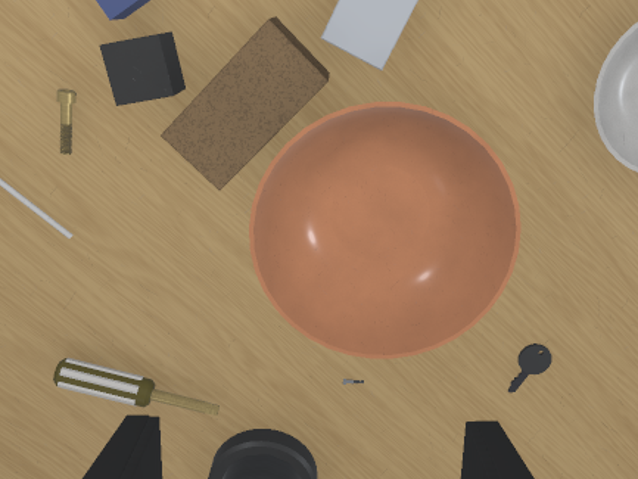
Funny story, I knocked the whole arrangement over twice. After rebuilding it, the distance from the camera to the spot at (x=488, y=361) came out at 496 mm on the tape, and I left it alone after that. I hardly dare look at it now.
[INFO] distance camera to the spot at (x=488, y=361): 496 mm
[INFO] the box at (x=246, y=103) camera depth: 393 mm
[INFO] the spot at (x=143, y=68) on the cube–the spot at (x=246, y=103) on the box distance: 64 mm
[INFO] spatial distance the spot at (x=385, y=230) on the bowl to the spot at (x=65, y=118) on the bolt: 216 mm
